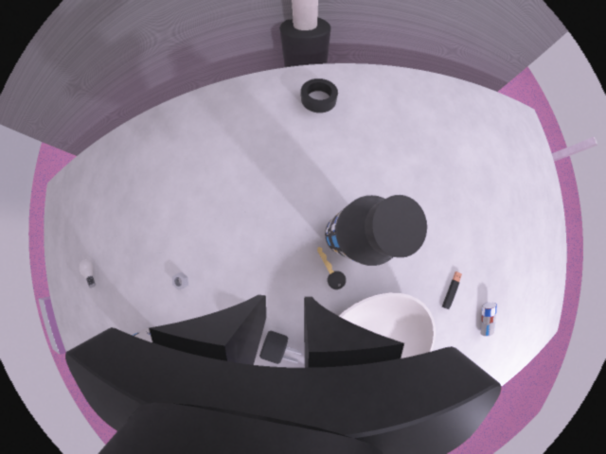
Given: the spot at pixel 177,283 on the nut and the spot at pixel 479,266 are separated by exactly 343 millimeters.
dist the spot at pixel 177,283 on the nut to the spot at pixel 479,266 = 343 millimeters
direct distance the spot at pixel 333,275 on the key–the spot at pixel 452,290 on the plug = 136 millimeters
